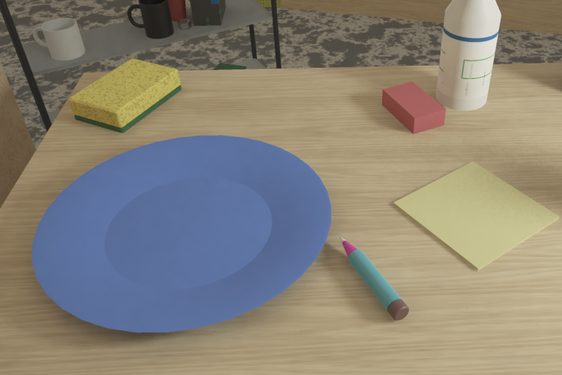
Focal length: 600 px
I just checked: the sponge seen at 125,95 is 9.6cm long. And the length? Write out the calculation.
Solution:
True size = 9.6 cm, as given
No estimate is needed, so the answer is 9.6 cm.
